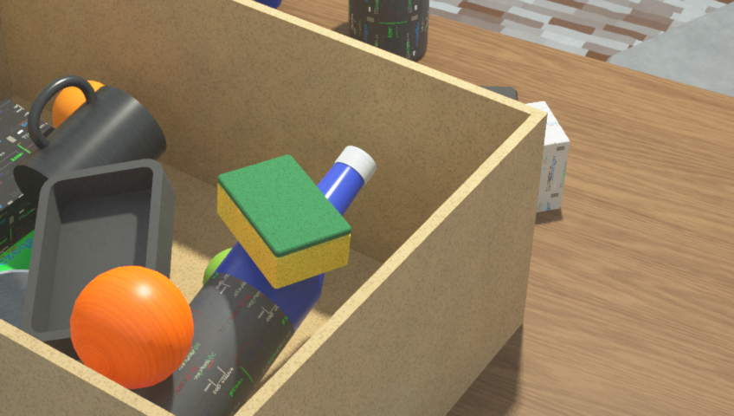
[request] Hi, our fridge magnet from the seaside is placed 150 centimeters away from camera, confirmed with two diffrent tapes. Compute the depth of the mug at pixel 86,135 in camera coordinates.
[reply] About 115 centimeters
